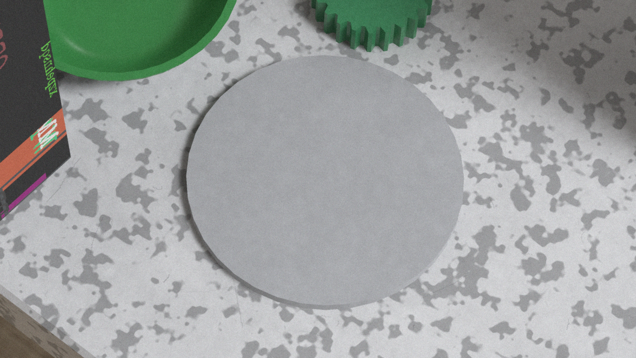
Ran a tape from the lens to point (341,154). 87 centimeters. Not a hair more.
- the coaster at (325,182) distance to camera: 86 centimeters.
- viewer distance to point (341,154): 87 centimeters.
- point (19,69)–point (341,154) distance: 15 centimeters.
